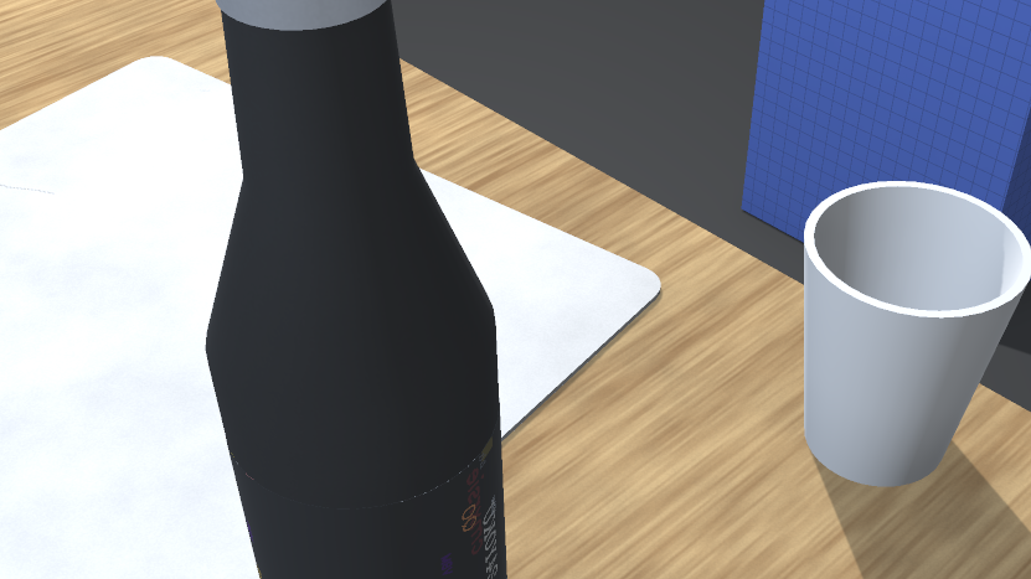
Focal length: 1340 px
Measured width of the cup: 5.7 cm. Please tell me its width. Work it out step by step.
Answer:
Actual span = 5.7 cm (given)
Answer: 5.7 cm
